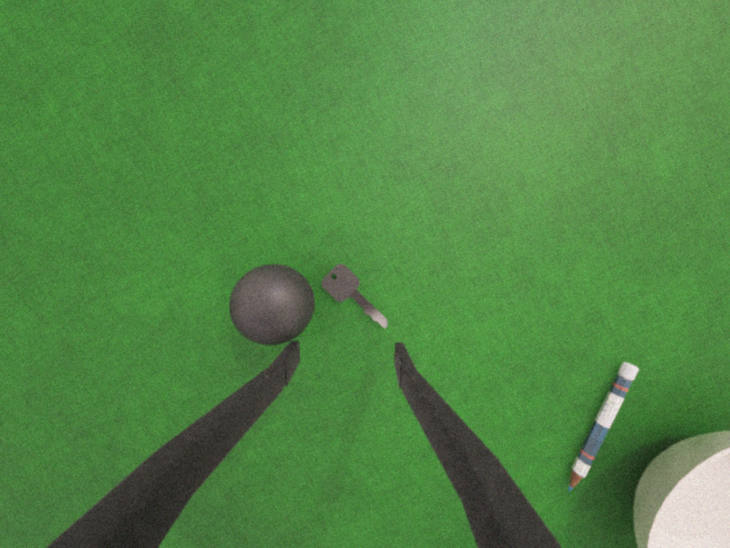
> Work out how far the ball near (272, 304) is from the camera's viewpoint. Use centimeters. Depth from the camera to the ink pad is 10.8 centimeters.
12.9 cm.
